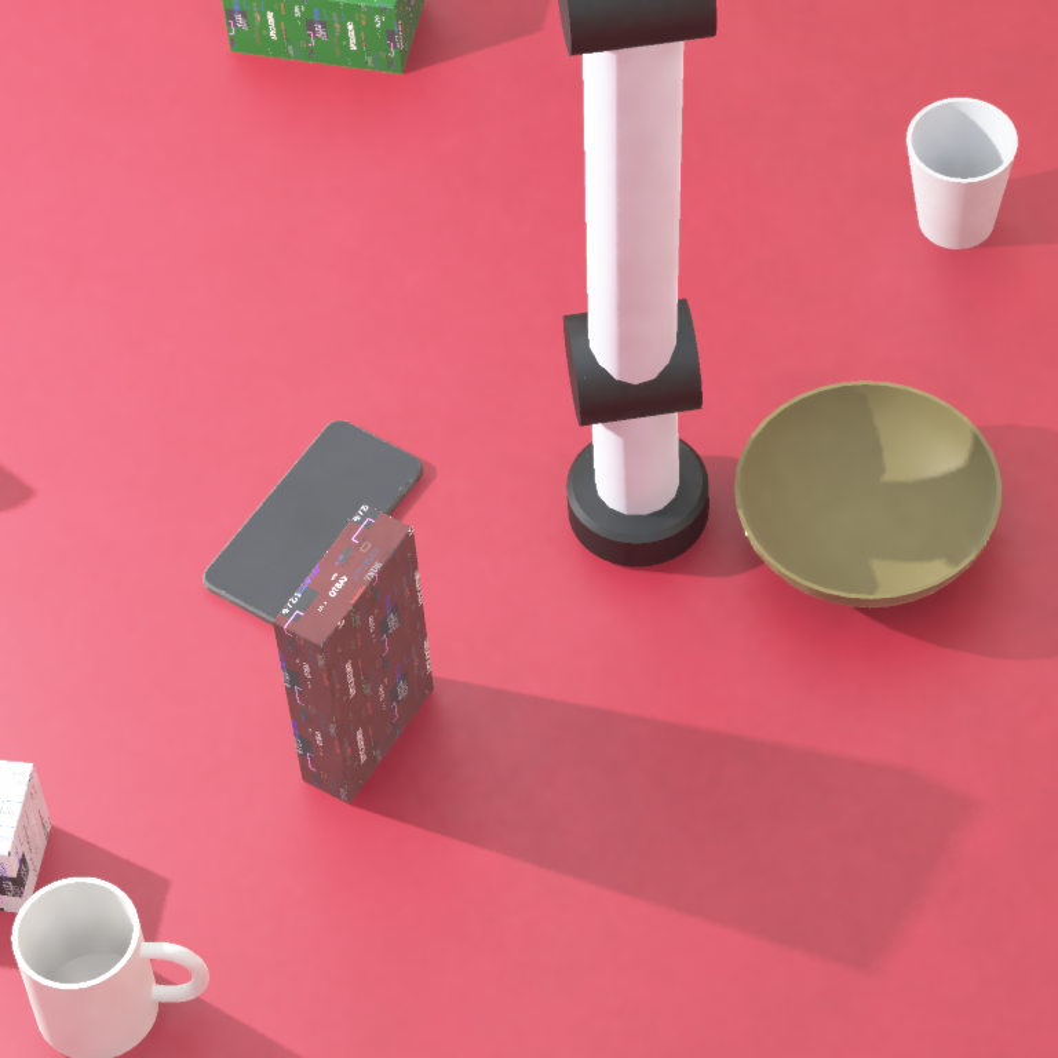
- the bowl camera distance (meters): 2.49
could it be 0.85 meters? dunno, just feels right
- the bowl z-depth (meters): 2.49
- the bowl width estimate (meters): 0.17
